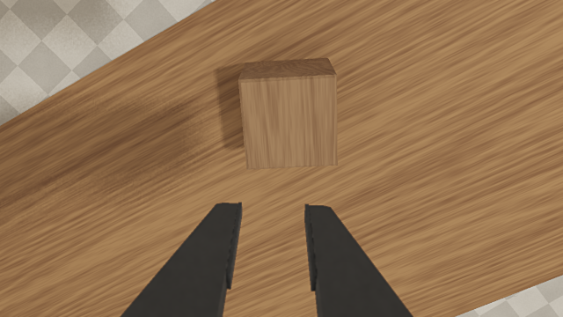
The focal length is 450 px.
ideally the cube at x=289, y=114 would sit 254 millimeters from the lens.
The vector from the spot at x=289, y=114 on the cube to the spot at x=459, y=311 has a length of 212 millimeters.
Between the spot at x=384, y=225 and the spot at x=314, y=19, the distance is 141 millimeters.
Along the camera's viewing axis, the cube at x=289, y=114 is 222 millimeters out.
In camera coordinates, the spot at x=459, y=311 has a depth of 328 millimeters.
